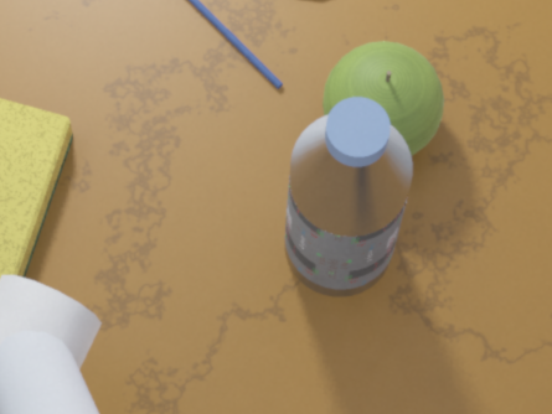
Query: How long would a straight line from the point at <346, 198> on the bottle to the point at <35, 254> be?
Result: around 215 millimetres
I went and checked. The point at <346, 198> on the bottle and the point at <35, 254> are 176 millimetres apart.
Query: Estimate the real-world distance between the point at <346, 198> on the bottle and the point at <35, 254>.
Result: 176 millimetres
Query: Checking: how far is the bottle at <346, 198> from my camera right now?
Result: around 735 millimetres
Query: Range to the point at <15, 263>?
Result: around 820 millimetres
